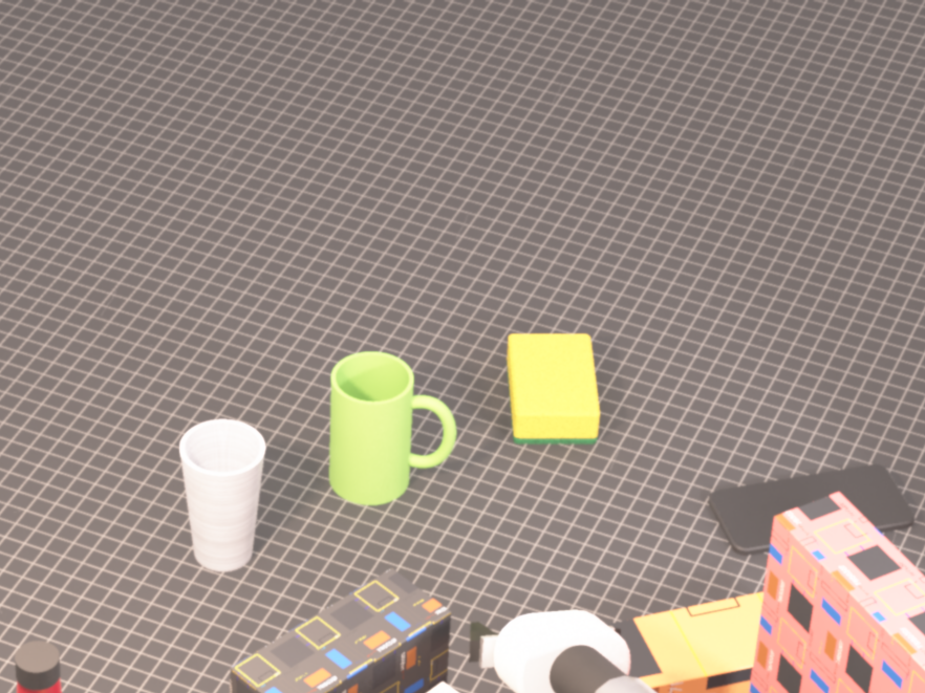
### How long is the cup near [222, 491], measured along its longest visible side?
~0.4 ft

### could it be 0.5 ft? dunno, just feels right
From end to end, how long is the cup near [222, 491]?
~0.4 ft

